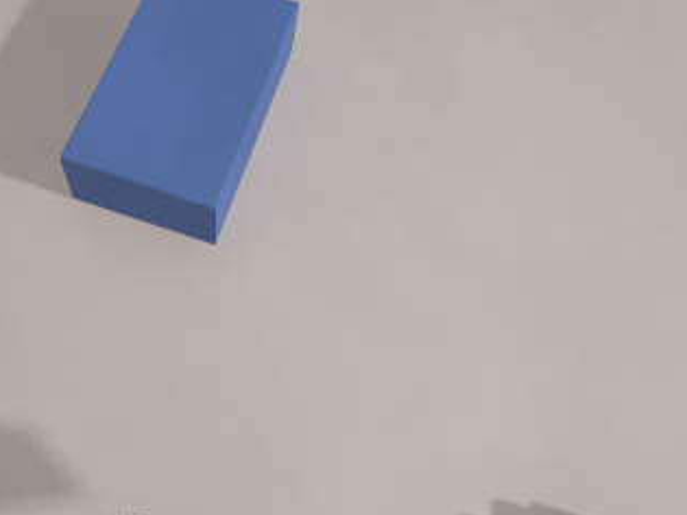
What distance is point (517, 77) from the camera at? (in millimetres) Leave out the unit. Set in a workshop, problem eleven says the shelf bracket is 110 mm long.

259

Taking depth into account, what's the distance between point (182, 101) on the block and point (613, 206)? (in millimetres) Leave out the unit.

141

